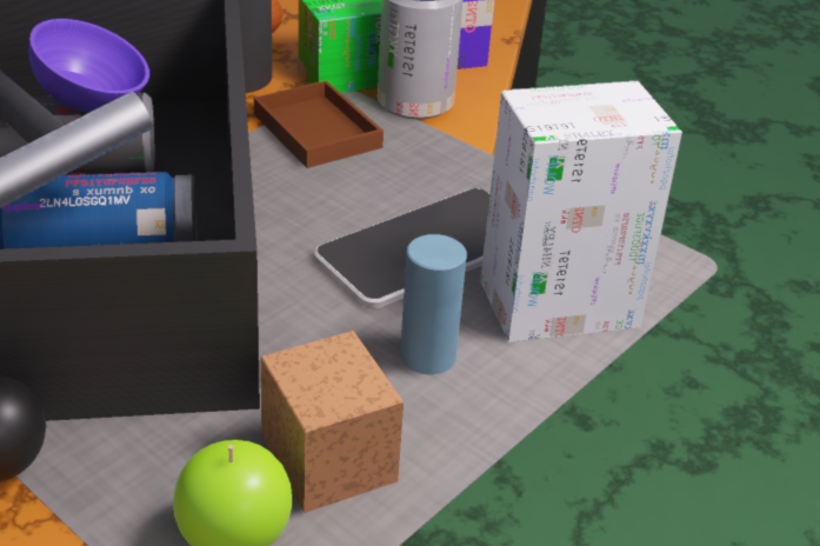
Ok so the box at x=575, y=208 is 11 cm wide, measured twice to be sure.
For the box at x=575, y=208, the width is 11 cm.
